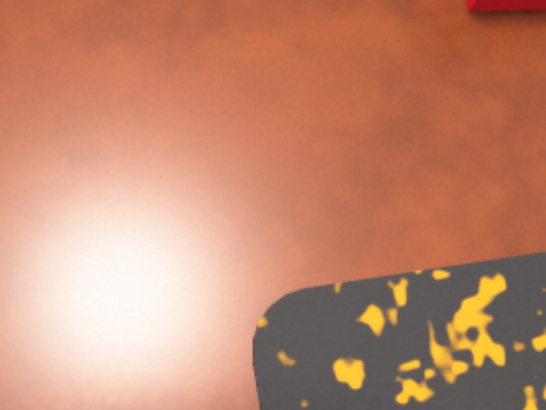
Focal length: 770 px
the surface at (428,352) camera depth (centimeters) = 19.7
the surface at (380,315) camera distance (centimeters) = 19.8
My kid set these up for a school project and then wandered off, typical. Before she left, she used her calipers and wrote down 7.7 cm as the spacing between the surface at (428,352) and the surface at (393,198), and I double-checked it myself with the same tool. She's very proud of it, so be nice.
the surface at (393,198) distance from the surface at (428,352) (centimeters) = 7.7
